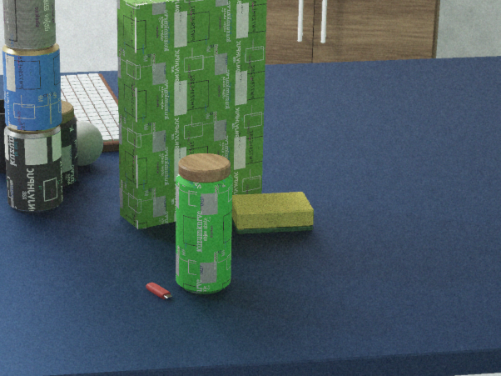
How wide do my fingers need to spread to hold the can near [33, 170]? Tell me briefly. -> Around 0.07 m across.
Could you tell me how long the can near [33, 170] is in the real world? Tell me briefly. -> My estimate is 0.11 m.
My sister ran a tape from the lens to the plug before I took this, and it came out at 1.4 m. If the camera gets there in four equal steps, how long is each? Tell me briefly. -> That would be 0.35 m.
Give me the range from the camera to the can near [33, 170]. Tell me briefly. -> That's 1.59 m.
